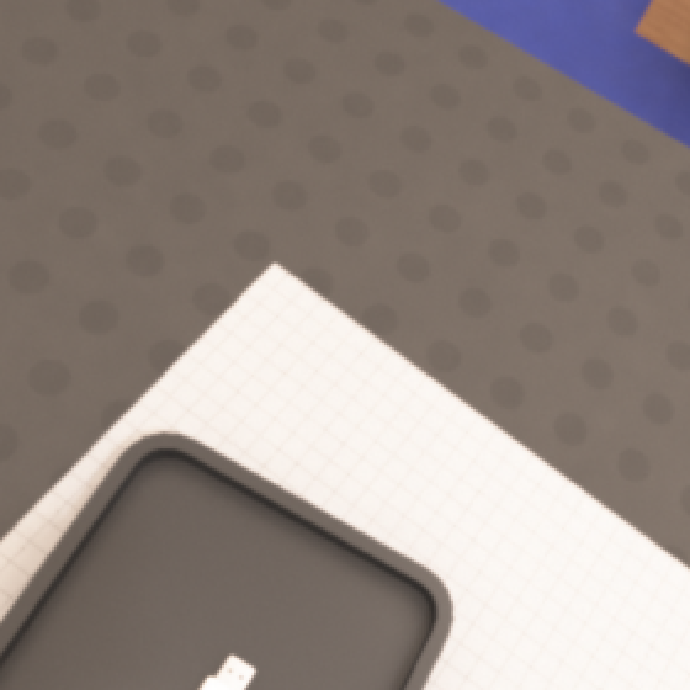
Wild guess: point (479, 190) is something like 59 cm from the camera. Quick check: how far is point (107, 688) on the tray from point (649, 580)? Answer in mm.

253 millimeters.

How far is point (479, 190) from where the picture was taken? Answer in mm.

510 millimeters.

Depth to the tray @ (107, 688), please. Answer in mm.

364 millimeters.

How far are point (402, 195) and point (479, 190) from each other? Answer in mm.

45 millimeters.

